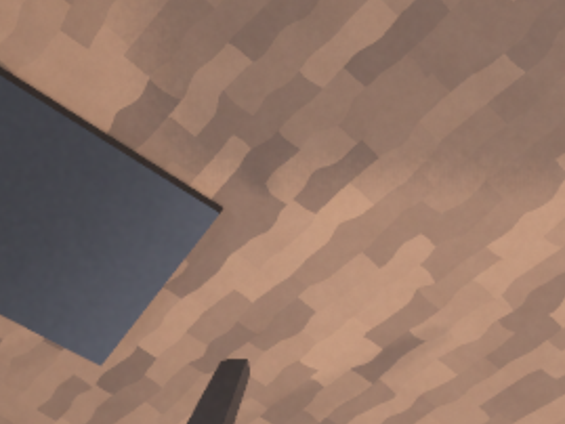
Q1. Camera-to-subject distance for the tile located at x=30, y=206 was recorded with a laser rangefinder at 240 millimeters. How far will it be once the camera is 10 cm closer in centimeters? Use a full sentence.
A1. That would be 14 cm.

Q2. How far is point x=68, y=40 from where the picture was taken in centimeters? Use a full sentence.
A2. Point x=68, y=40 is at a depth of 20.2 cm.

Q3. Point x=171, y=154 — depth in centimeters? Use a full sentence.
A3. The range from the camera to point x=171, y=154 is 21.7 cm.

